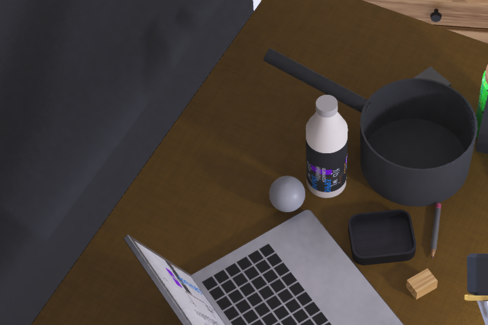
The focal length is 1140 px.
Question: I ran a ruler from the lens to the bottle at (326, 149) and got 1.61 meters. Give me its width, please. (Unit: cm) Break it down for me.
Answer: Depth = 161.0 cm (your figure)
Edges: (306, 146), (347, 146)
Span in pixels = 347 - 306 = 41 px
Actual span = depth * span in pixels / focal length = 161.0 * 41 / 1140 = 5.8 cm
